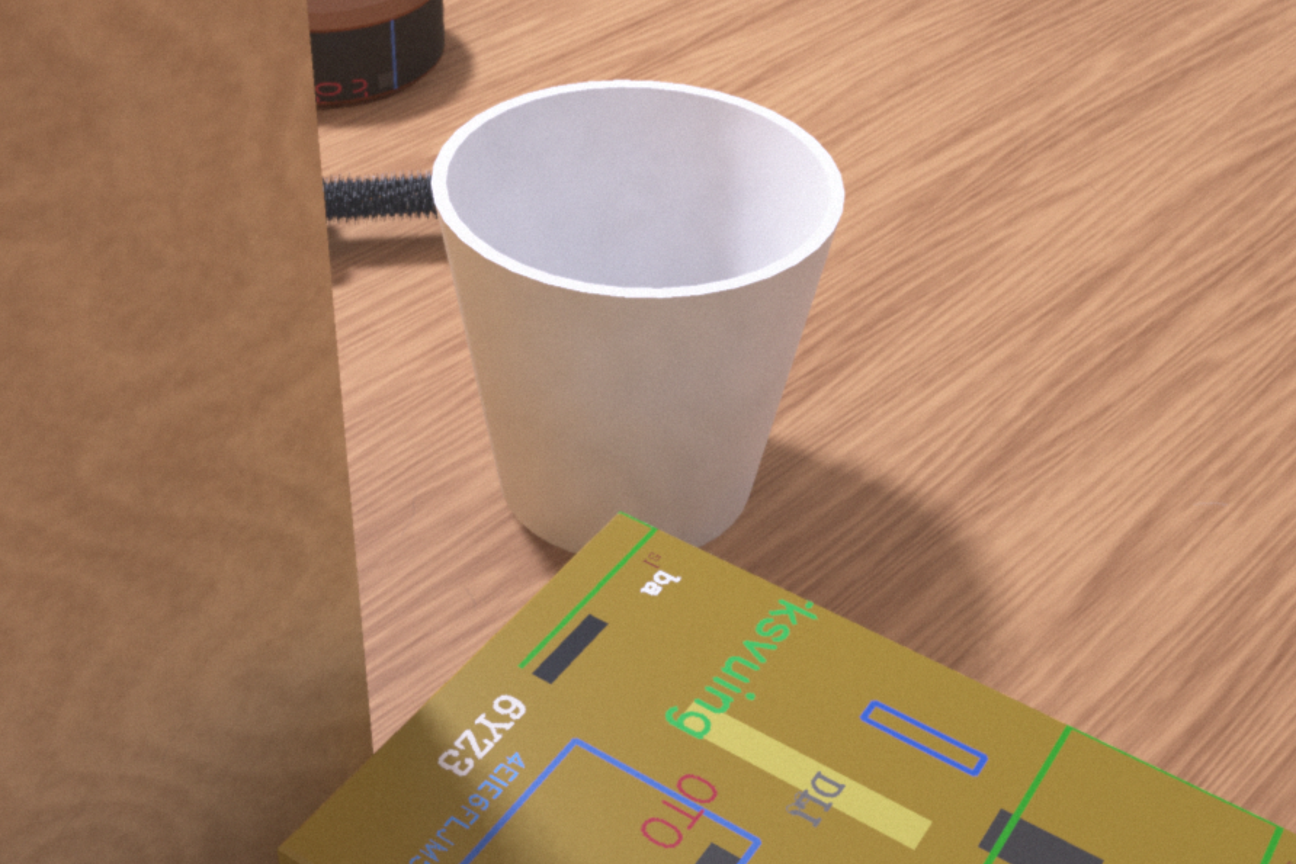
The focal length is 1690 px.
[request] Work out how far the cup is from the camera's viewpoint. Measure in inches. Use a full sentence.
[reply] The camera depth at the cup is 13.8 in.
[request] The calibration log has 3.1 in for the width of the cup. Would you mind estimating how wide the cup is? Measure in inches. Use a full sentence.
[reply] Edge to edge, the cup spans 3.1 in.
